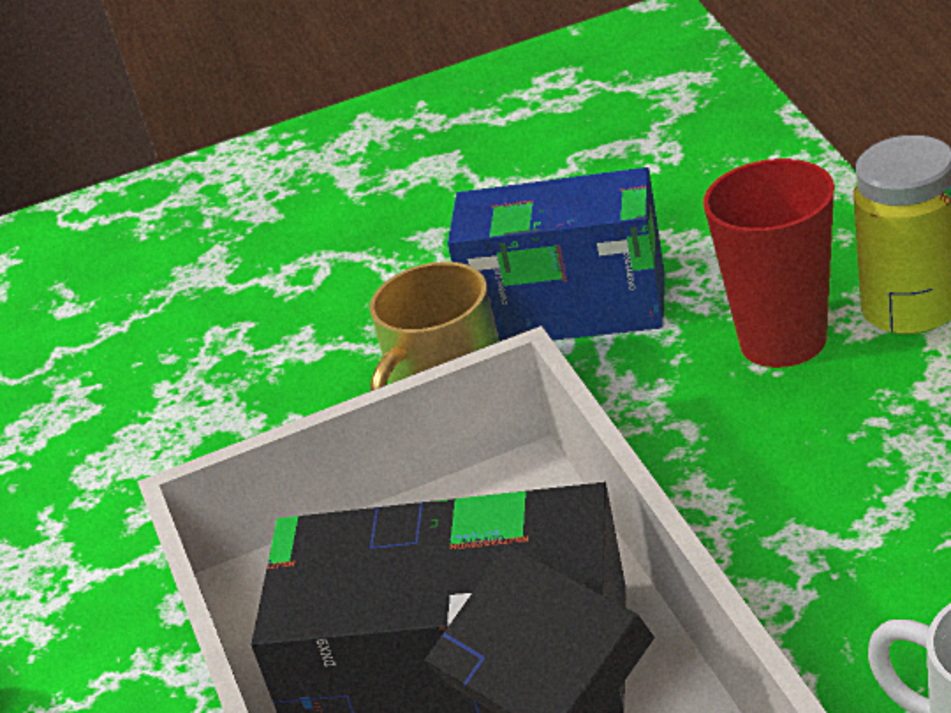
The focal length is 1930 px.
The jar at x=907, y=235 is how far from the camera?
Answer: ~114 cm.
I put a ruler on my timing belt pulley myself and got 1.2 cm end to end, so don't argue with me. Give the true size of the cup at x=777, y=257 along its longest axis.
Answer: ~12.5 cm.
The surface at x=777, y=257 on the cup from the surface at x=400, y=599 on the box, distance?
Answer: ~33 cm.
